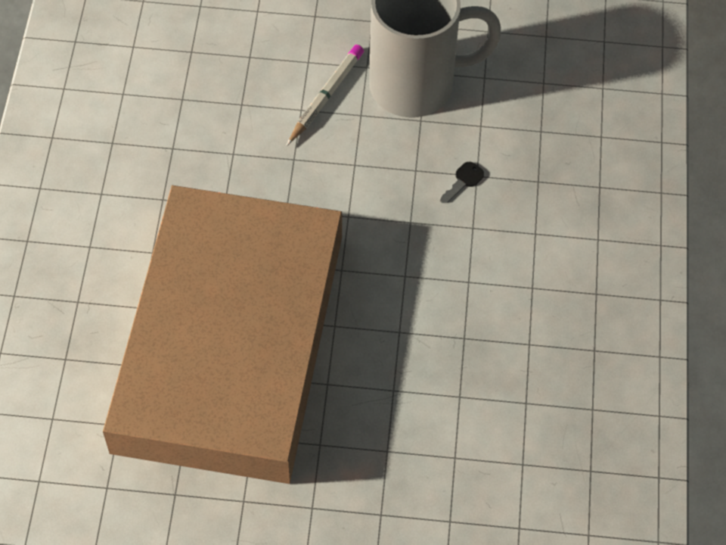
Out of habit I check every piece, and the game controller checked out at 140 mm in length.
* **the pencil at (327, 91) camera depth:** 1339 mm.
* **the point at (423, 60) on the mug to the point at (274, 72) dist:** 151 mm.
